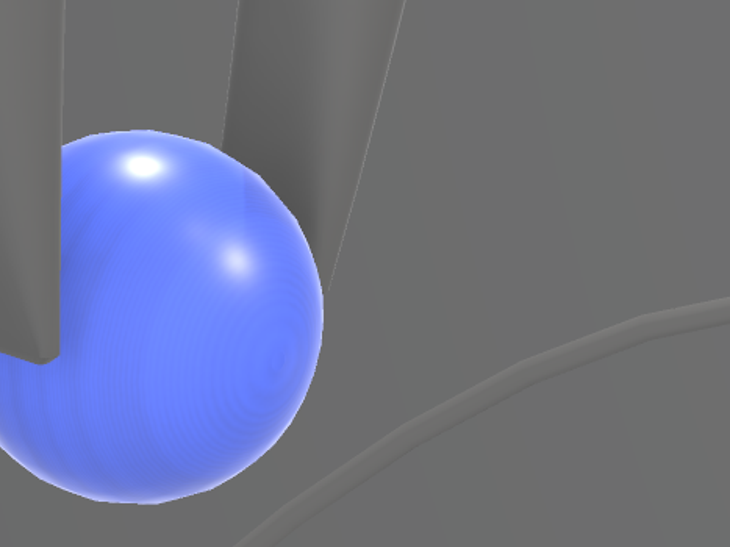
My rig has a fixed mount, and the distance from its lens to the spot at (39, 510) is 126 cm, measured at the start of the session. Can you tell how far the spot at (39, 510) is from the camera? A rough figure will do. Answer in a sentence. The stated value is 126 cm.
